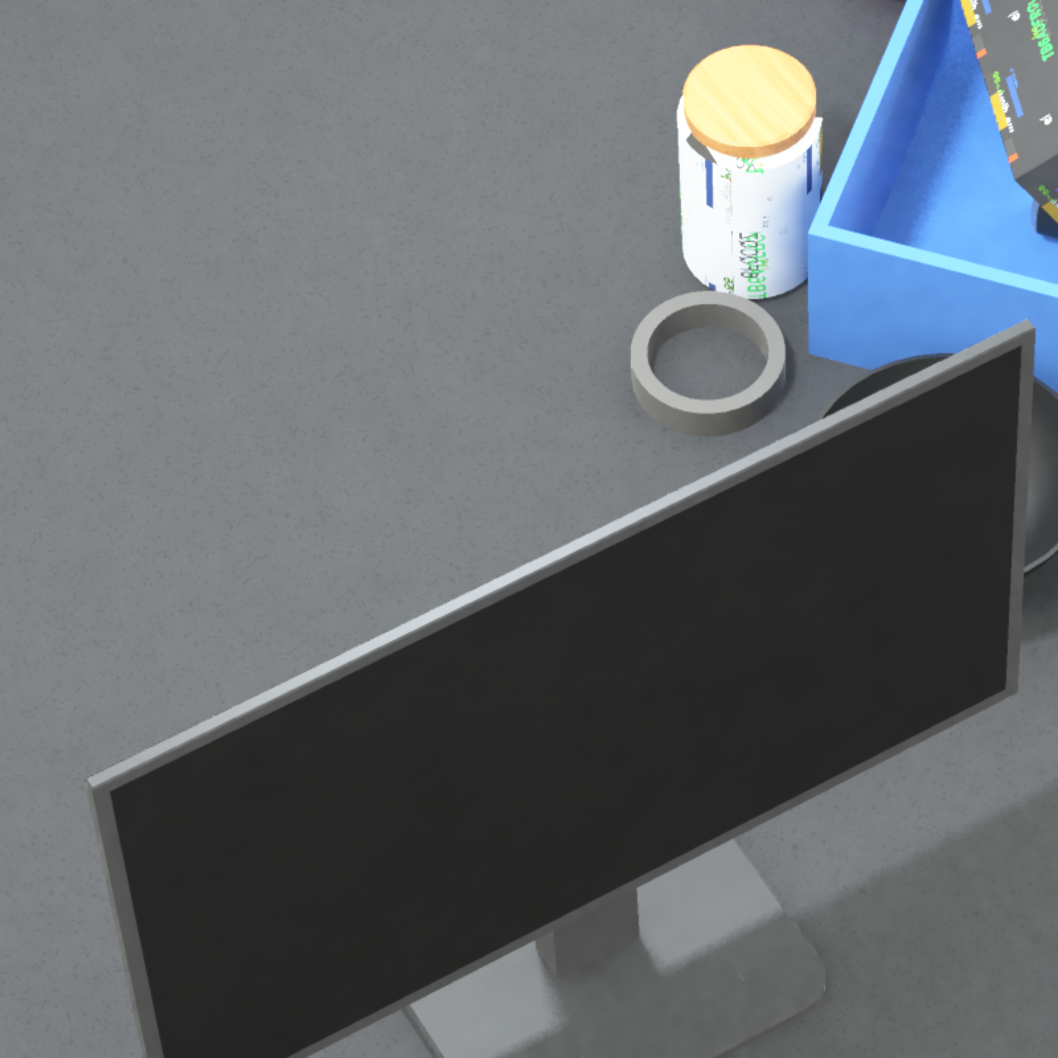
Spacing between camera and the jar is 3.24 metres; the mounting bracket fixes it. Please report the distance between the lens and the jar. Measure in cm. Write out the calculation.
Depth = 324.0 cm (from the question)
So the depth is 324.0 cm.
